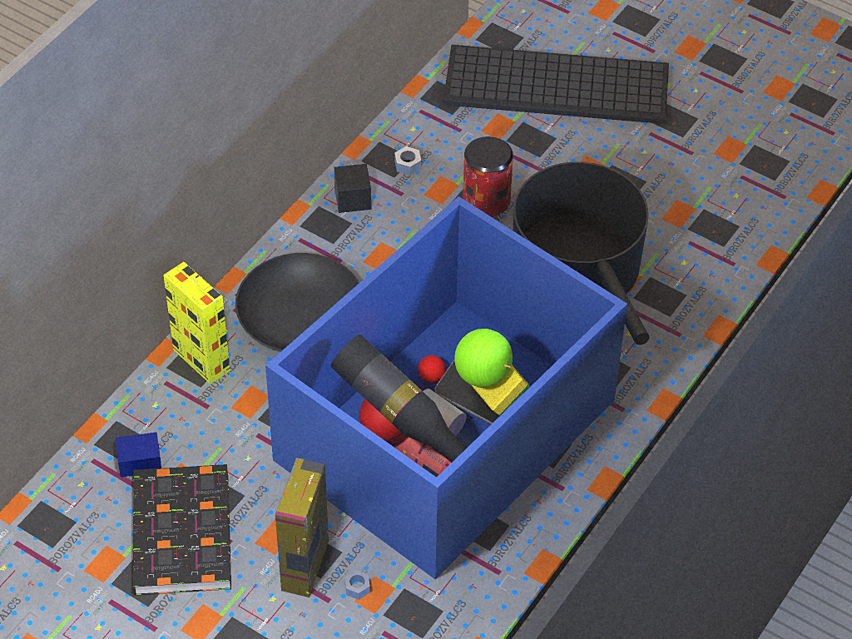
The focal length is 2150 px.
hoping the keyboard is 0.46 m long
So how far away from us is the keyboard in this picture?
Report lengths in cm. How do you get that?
Physical size ≈ 35.7 cm
Opposite edges: (447, 74), (666, 93)
Size in pixels = √((666 − 447)² + (93 − 74)²) = 220 px
Distance = focal length × physical size / size in pixels = 2150 × 35.7 / 220 = 348.9 cm
